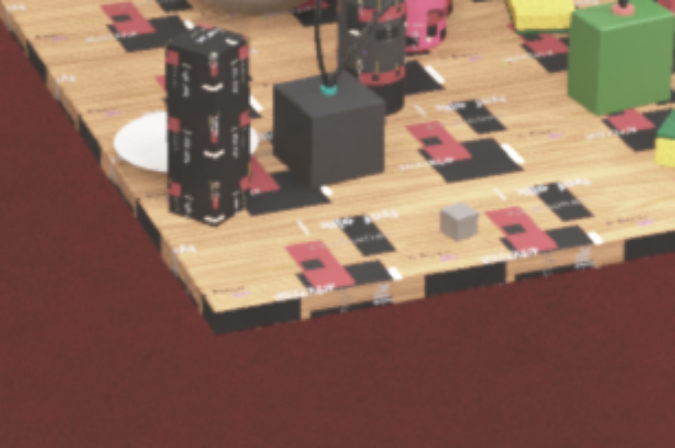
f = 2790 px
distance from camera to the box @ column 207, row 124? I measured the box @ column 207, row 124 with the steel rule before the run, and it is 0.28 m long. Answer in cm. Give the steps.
Physical size ~ 28.0 cm, as given
Endpoints: (207, 25), (207, 225)
Apparent size = 225 - 25 = 200 px
Depth = focal length * physical size / apparent size = 2790 * 28.0 / 200 = 390.6 cm
